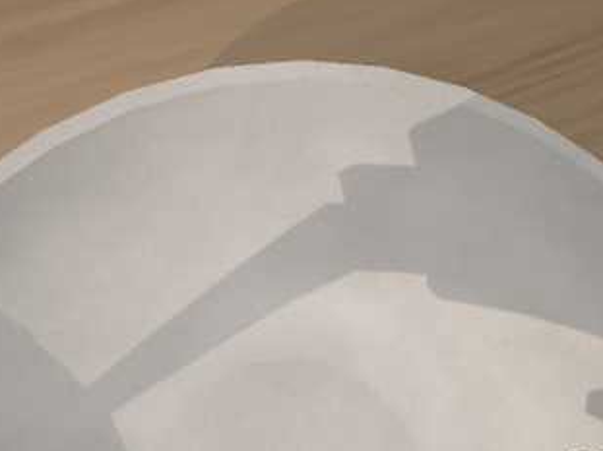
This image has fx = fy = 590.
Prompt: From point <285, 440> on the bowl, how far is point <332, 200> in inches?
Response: 2.2

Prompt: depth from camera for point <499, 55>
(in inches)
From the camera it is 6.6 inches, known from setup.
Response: 6.6

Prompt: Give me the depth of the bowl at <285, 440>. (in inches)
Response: 5.1

